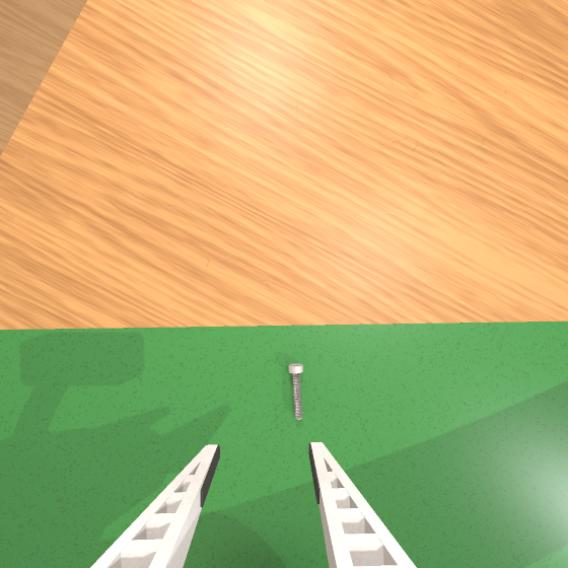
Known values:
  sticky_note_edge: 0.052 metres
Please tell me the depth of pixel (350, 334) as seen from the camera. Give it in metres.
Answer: Its depth is about 0.256 metres.
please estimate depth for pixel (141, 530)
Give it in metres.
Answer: Looks like 0.079 metres.
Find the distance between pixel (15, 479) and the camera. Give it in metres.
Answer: Roughly 0.247 metres from the viewpoint.
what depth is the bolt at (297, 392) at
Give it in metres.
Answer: I'd say 0.246 metres.
